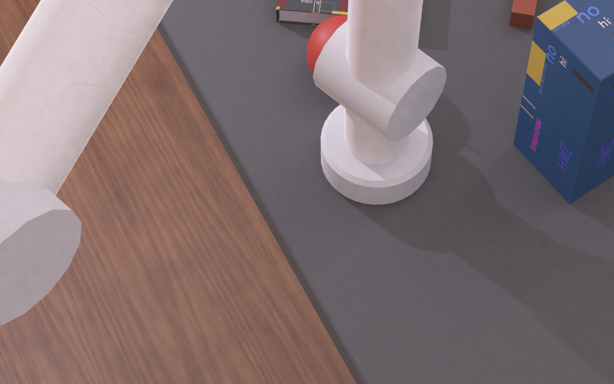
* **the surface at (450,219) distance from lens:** 130 cm
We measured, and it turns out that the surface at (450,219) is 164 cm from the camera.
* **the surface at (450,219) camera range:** 164 cm
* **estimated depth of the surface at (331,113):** 166 cm
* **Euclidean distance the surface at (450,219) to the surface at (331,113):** 17 cm
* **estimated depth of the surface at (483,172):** 167 cm
